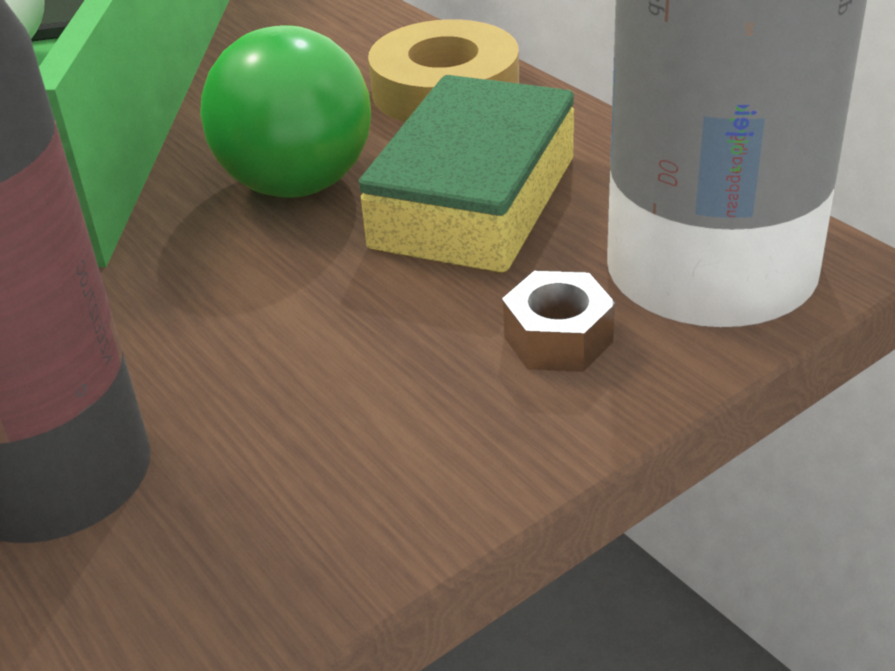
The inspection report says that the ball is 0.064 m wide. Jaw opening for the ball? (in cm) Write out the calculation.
Actual size ≈ 6.4 cm (given)
So the width is 6.4 cm.
